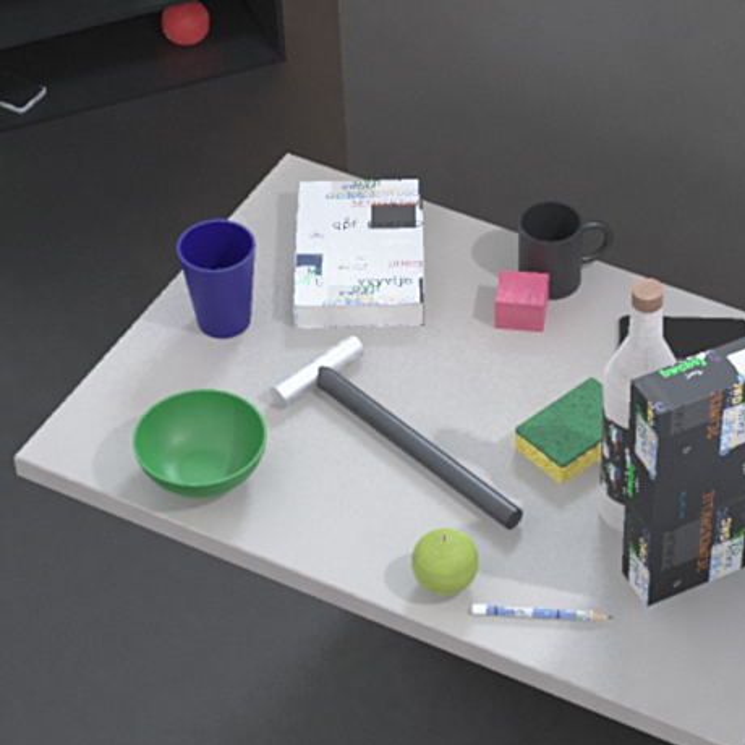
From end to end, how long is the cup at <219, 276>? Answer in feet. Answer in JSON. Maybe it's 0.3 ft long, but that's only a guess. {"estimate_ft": 0.4}
